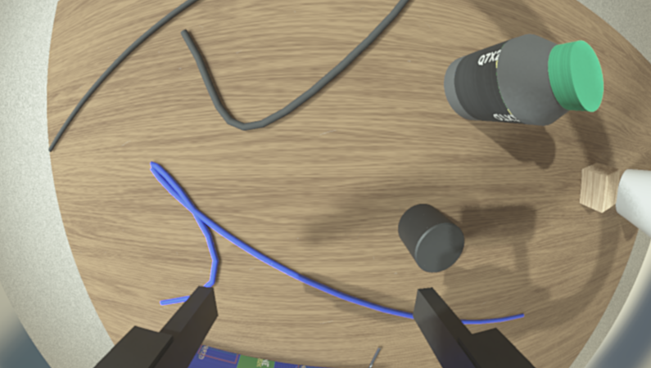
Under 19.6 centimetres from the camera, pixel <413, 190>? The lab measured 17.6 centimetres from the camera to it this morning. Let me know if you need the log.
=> Yes.
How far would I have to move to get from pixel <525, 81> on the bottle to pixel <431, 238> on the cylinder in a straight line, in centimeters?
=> About 10 centimetres.
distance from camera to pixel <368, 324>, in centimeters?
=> About 20.5 centimetres.
